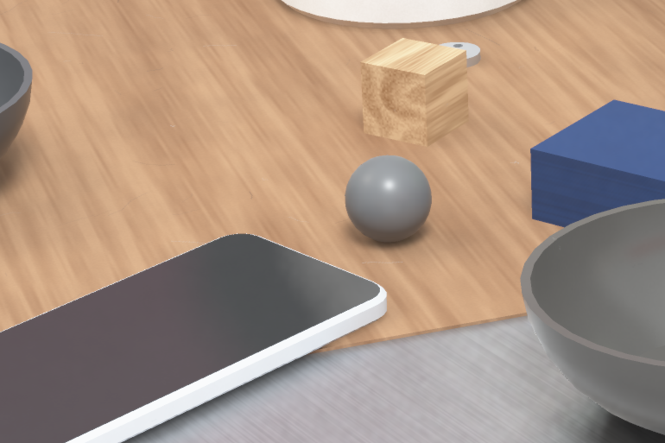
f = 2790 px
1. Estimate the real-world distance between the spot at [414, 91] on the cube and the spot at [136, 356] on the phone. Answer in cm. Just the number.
20.1
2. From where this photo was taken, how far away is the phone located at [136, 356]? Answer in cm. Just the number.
86.3
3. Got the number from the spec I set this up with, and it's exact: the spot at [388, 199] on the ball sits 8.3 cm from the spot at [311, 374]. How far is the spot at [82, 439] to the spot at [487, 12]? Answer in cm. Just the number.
35.8
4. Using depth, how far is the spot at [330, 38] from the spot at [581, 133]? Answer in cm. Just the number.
18.4
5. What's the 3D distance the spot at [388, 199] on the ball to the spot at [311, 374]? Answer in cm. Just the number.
8.3
